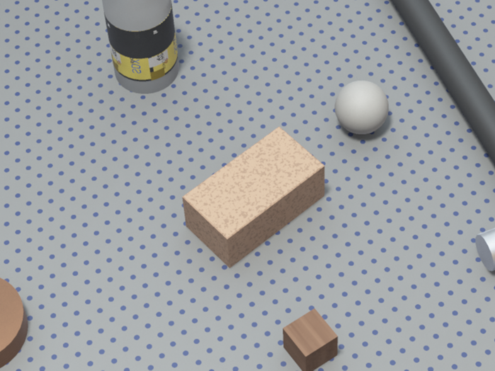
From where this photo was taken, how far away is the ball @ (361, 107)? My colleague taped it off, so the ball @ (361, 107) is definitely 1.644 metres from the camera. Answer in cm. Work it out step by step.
Depth ≈ 164.4 cm (from the question)
No estimate is needed, so the answer is 164.4 cm.
